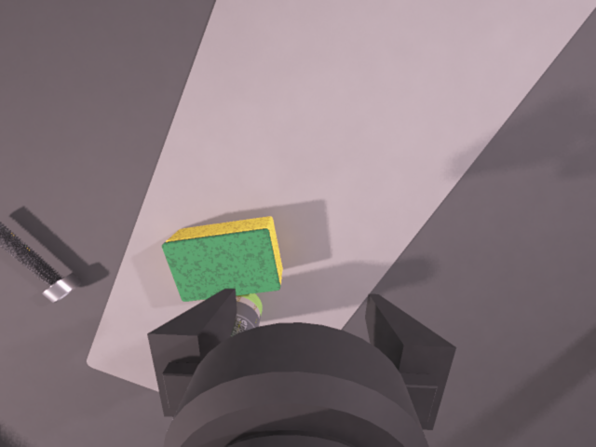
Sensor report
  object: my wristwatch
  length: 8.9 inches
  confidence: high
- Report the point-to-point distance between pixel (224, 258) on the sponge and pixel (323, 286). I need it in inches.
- approx 4.5 inches
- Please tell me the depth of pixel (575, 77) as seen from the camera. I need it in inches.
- It's about 8.6 inches away.
